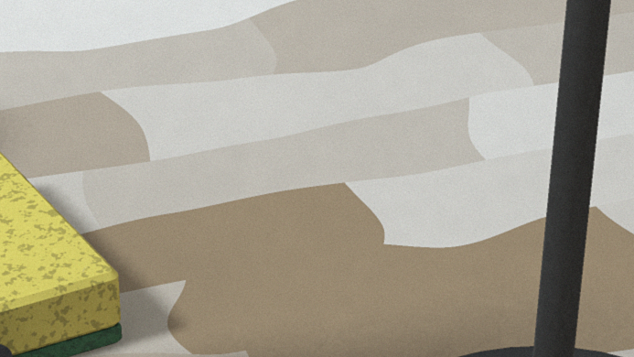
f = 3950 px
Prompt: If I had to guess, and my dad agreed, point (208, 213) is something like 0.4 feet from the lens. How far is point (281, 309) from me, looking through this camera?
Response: Point (281, 309) sits about 4.2 feet away.

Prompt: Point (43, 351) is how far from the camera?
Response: It's about 4.1 feet away.

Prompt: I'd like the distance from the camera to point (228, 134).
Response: Its depth is about 4.6 feet.

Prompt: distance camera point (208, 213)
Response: About 4.4 feet.

